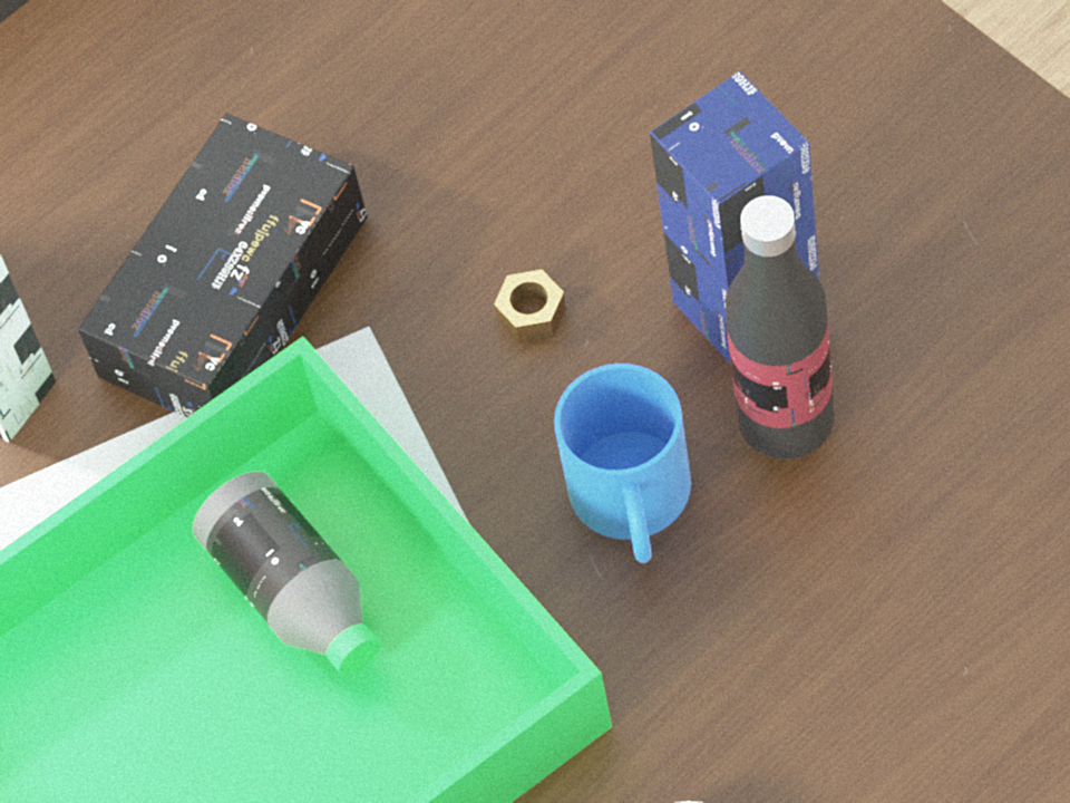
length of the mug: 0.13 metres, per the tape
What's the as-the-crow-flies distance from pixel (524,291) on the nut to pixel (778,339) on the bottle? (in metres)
0.26 metres
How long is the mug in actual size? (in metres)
0.13 metres
